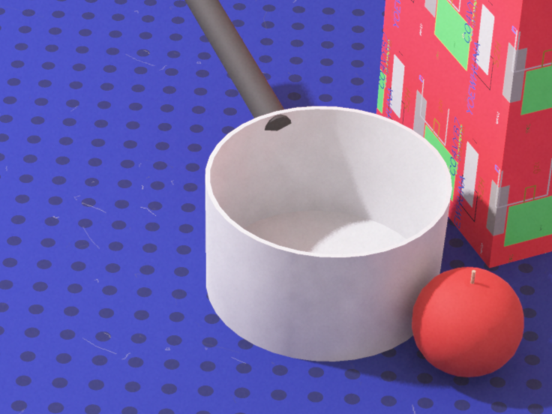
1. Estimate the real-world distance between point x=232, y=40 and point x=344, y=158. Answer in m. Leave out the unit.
0.12
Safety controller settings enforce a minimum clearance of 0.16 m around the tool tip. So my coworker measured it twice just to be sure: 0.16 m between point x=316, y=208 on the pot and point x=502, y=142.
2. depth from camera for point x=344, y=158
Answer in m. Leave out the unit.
1.61
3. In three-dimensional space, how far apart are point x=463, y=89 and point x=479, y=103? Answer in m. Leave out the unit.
0.02
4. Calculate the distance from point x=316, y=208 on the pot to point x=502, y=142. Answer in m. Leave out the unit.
0.16
